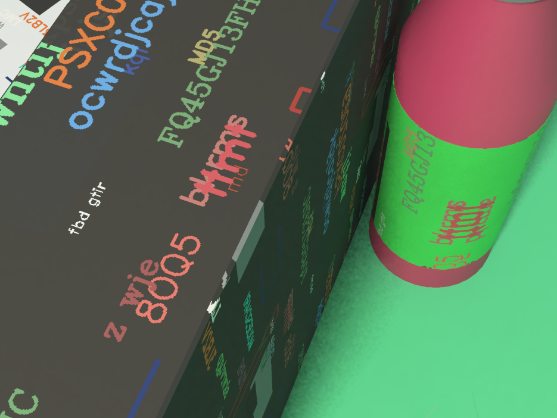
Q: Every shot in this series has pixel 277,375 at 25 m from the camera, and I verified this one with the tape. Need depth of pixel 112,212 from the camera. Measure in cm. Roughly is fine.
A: 16cm
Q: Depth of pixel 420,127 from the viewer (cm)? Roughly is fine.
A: 24cm
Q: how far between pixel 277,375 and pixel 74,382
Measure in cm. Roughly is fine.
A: 12cm
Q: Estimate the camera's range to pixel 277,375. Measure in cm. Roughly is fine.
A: Roughly 25cm. The 25 m figure must have the wrong number or unit.
